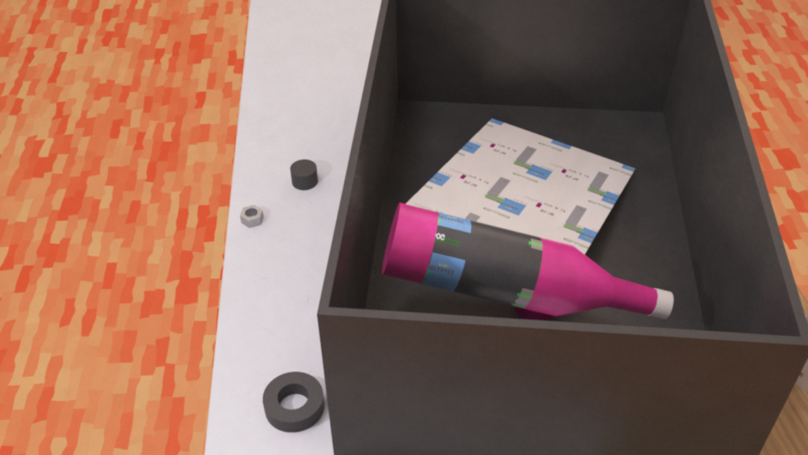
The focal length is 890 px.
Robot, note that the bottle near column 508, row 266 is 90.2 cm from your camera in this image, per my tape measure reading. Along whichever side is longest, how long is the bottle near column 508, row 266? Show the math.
Distance = 90.2 cm, as given
Edges: (388, 238), (672, 306)
Size in pixels = √((672 - 388)² + (306 - 238)²) = 292 px
Physical size = distance × size in pixels / focal length = 90.2 × 292 / 890 = 29.6 cm
